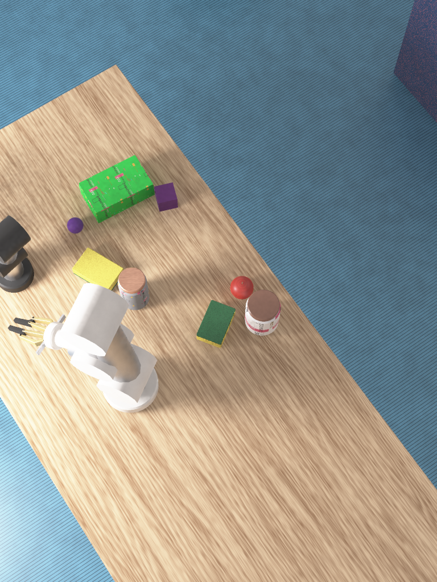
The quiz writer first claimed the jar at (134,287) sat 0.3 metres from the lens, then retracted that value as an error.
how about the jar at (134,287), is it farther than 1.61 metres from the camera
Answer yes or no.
yes
